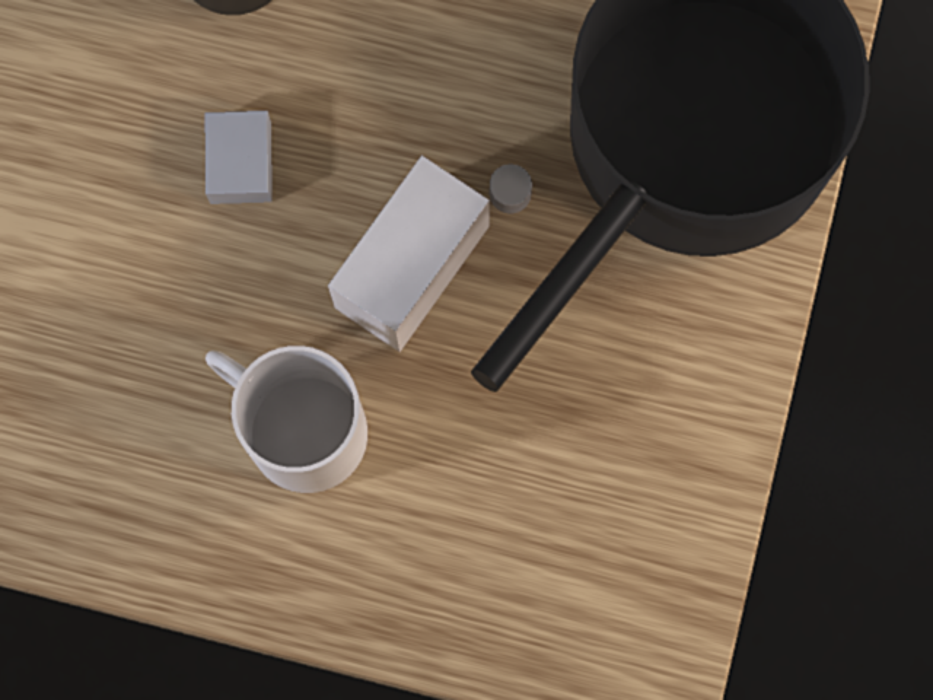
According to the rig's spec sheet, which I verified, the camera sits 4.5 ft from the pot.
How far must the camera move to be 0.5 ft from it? 4 ft
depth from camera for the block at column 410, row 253 4.2 ft
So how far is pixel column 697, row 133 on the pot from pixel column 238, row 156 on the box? 1 ft
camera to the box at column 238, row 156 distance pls 4.4 ft
